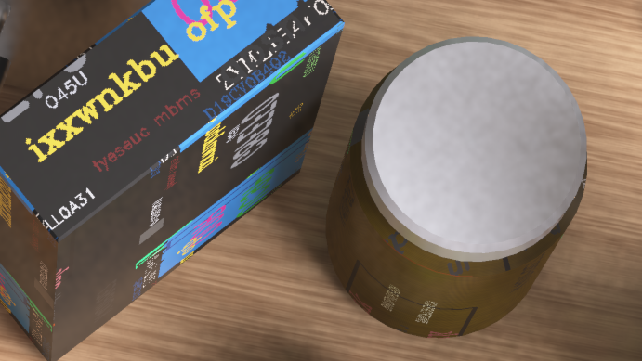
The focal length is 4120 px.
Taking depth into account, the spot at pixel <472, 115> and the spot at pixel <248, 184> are 3 inches apart.
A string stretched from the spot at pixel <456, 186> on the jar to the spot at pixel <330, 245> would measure 4 inches.
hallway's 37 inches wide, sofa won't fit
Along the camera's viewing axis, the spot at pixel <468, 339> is 48 inches out.
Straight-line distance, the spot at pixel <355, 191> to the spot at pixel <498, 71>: 2 inches.
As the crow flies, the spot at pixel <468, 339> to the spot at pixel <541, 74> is 5 inches.
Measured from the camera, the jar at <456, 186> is 43 inches away.
